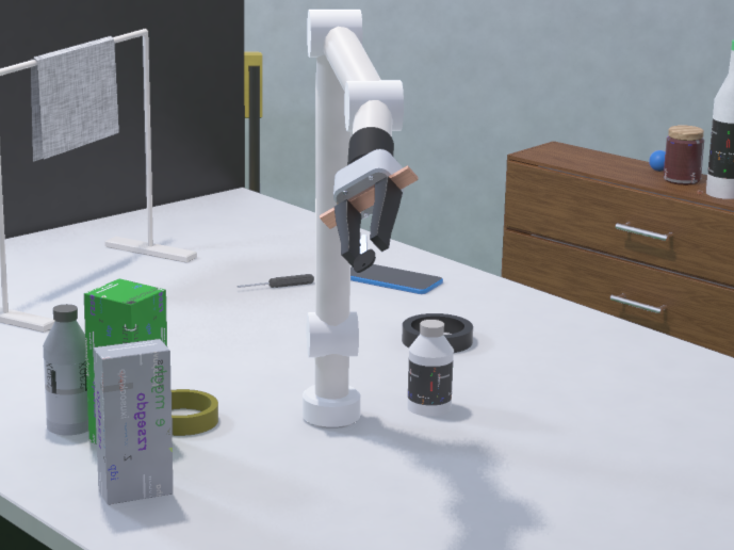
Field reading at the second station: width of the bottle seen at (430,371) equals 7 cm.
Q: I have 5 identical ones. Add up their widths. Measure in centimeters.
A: 35 cm
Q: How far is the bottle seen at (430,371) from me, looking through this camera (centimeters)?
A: approximately 279 cm
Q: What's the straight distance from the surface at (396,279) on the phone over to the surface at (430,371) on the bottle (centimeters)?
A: approximately 65 cm
